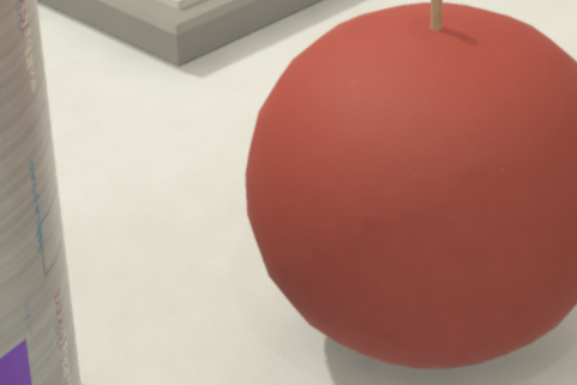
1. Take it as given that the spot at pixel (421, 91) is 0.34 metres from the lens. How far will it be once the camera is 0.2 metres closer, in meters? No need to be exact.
0.14 metres
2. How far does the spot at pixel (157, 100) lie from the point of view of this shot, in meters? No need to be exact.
approximately 0.49 metres
